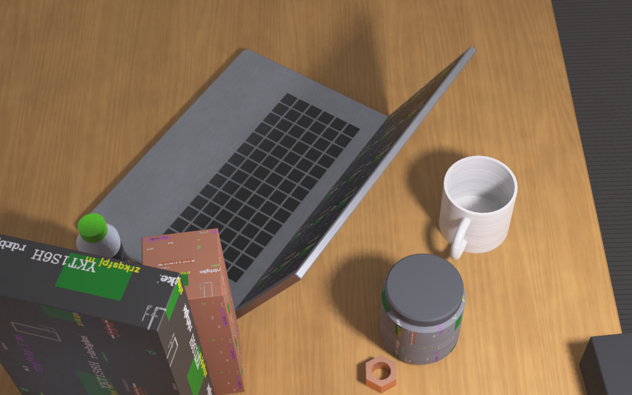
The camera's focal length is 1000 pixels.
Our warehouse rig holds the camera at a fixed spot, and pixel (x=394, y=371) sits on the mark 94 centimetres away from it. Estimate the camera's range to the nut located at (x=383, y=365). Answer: About 95.1 centimetres.
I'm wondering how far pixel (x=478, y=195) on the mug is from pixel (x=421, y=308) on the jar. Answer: About 21.3 centimetres.
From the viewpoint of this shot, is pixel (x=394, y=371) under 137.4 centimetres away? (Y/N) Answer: Y.
